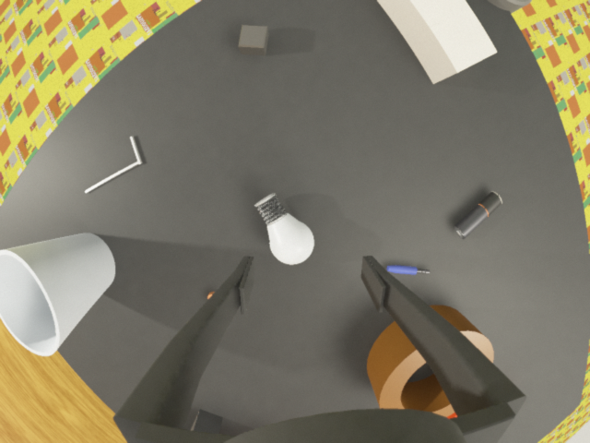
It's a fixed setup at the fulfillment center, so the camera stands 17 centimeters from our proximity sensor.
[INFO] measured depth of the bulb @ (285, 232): 19.4 centimeters
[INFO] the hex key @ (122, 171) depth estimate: 20.6 centimeters
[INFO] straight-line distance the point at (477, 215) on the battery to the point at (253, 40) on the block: 22 centimeters
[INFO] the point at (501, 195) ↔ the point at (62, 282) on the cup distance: 35.5 centimeters
